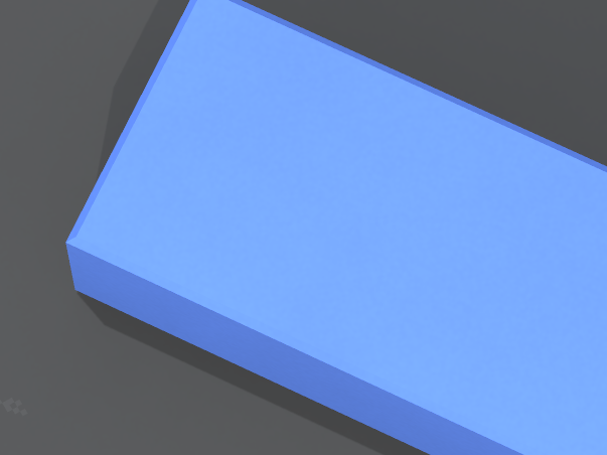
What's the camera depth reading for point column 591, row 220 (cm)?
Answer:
~63.4 cm
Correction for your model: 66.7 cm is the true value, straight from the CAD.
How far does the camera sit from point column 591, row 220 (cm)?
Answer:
66.7 cm
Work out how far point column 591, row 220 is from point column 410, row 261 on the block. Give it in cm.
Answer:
~2.5 cm
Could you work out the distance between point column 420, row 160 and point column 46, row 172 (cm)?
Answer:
~5.9 cm
